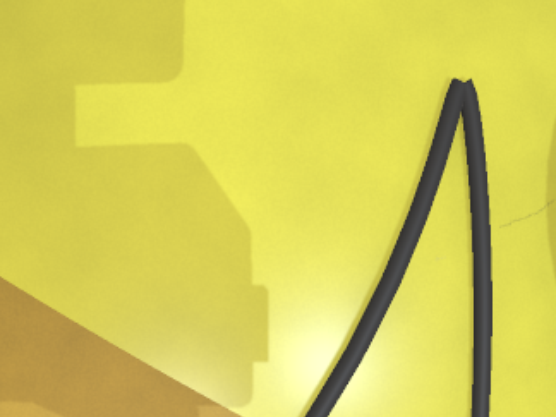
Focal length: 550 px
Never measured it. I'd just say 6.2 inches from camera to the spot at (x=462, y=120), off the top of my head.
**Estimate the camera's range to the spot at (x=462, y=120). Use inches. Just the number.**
5.8

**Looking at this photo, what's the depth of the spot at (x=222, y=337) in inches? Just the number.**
5.5

